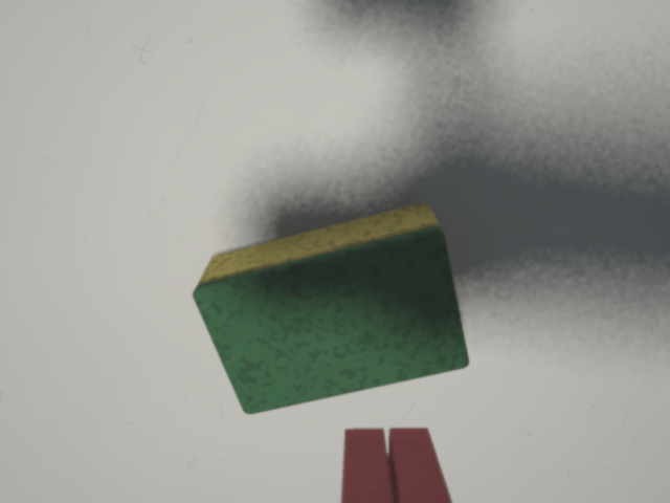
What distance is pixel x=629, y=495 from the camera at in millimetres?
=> That's 287 mm.
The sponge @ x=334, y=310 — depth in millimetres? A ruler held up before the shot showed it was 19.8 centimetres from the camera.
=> 198 mm, going by the figure you gave.
